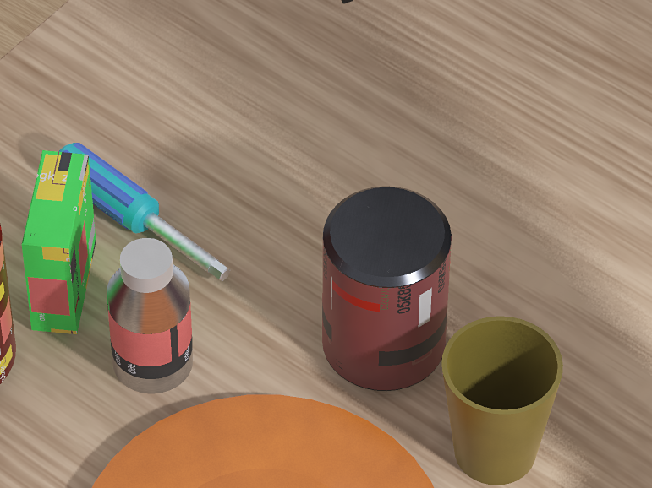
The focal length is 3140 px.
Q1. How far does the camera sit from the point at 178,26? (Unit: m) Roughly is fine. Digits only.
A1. 2

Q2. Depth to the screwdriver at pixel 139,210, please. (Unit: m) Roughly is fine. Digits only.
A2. 1.9

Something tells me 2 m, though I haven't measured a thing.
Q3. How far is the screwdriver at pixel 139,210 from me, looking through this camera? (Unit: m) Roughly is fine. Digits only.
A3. 1.9

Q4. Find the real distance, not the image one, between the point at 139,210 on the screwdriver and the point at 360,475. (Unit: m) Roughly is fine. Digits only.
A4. 0.2

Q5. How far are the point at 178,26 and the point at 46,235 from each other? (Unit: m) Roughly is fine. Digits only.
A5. 0.3

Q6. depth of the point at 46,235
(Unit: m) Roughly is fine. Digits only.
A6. 1.8

